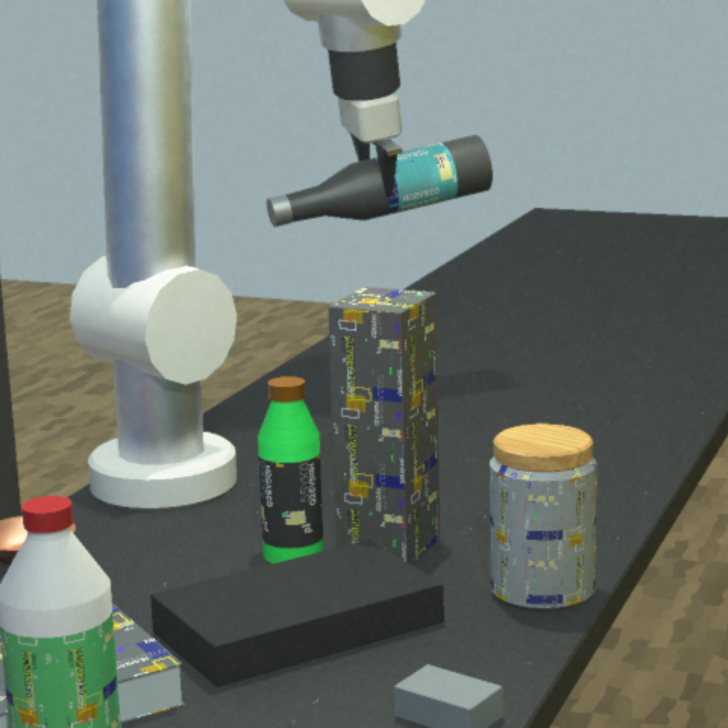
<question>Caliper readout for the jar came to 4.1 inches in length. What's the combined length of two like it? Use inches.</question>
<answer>8.2 inches</answer>
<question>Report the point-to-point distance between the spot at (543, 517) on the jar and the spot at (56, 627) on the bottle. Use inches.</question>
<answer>Approximately 11.6 inches</answer>
